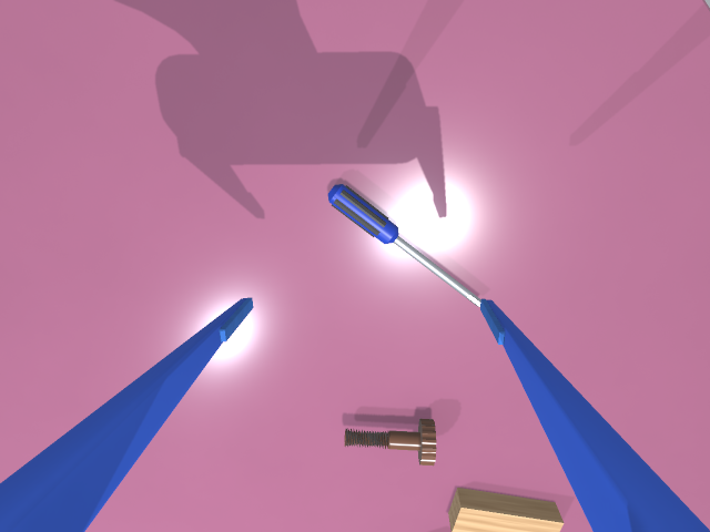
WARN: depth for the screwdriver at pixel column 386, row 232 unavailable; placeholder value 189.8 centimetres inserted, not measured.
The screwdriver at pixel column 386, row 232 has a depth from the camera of 21.5 centimetres.
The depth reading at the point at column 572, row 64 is 18.9 centimetres.
